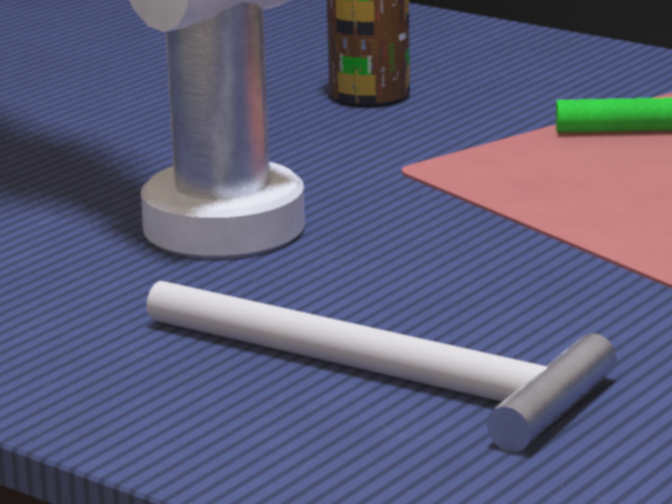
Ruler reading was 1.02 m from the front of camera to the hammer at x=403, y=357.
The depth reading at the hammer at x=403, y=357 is 1.02 m.
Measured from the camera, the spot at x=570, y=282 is 1.14 m away.
